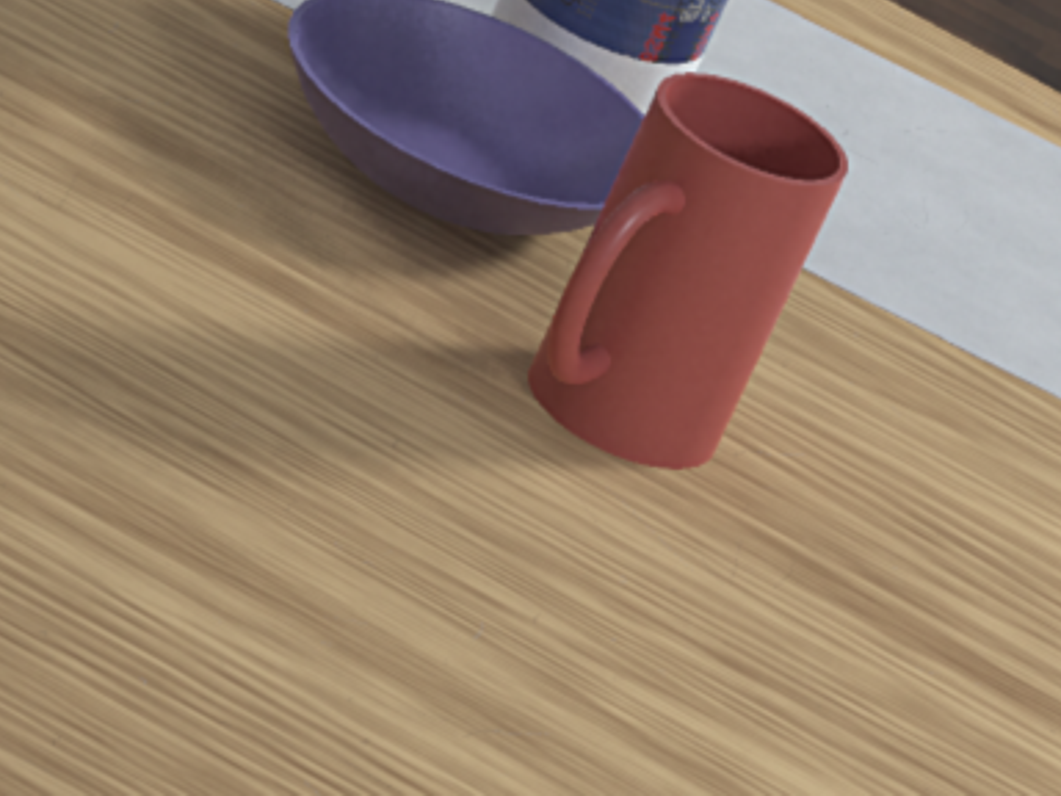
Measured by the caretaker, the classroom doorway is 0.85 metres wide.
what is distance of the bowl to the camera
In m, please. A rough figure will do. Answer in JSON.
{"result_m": 1.9}
